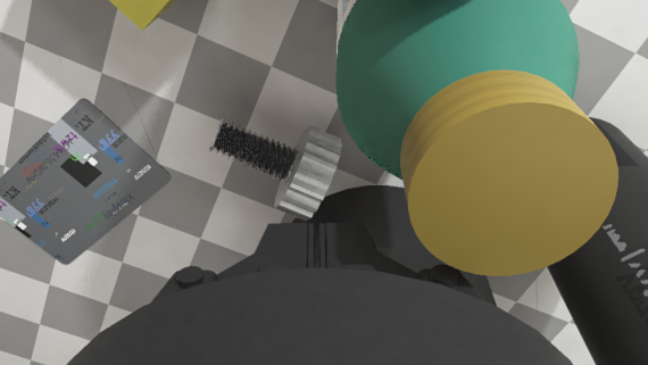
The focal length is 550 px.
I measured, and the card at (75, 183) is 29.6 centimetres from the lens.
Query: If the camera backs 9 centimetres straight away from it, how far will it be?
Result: 38.6 centimetres
